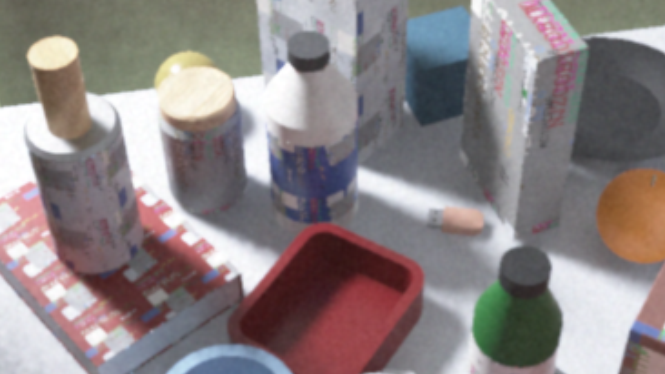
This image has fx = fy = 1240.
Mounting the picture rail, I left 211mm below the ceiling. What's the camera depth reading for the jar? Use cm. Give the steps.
Physical size ≈ 11.5 cm
Edge pixels: (194, 67), (208, 213)
Apparent size = √((208 - 194)² + (213 - 67)²) = 147 px
Depth = focal length × physical size / apparent size = 1240 × 11.5 / 147 = 97.0 cm
